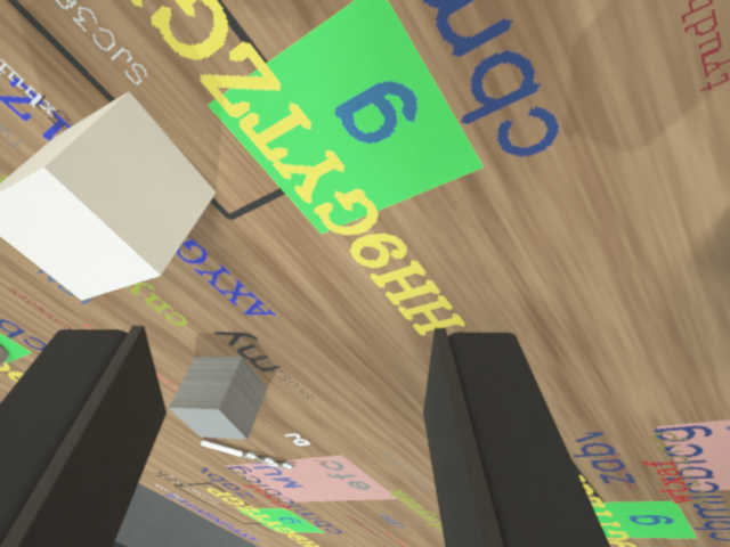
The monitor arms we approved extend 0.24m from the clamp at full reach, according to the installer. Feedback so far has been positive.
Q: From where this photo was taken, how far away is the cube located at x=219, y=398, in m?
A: 0.182
